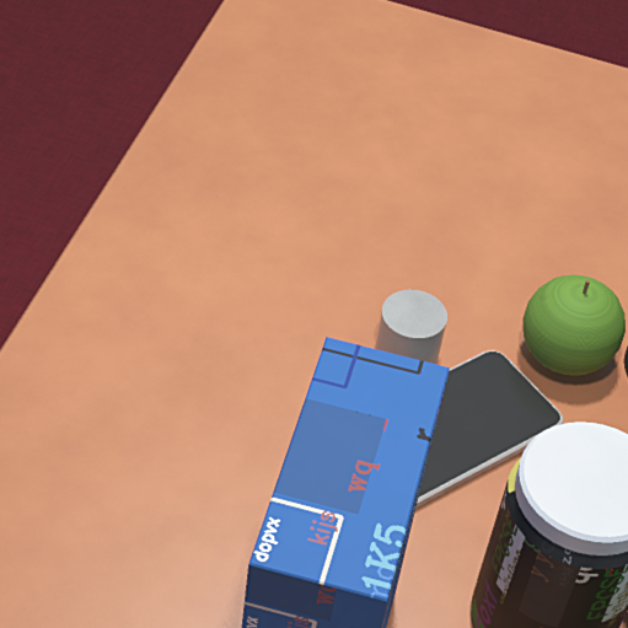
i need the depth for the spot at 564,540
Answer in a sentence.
The distance from the camera to the spot at 564,540 is 78.2 centimetres.
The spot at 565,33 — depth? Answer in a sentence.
The distance between the lens and the spot at 565,33 is 257.3 centimetres.
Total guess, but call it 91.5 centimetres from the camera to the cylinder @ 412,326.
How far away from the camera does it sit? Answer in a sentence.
Along the camera's viewing axis, the cylinder @ 412,326 is 99.3 centimetres out.
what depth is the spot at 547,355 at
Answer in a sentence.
The range from the camera to the spot at 547,355 is 99.6 centimetres.
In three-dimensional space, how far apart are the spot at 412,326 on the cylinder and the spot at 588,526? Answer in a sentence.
In the real scene, the spot at 412,326 on the cylinder and the spot at 588,526 are separated by 24.4 centimetres, point to point.
